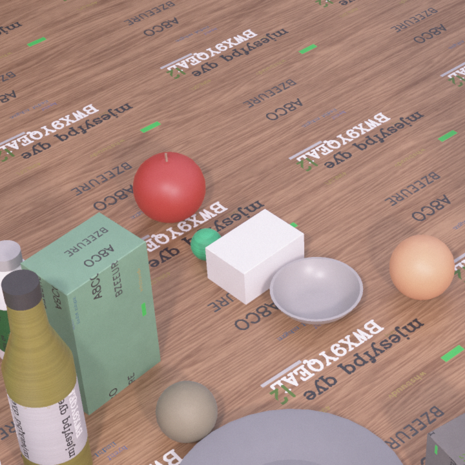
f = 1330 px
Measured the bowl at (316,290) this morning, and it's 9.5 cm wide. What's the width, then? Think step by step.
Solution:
Real size: about 9.5 cm (given)
So the width is 9.5 cm.
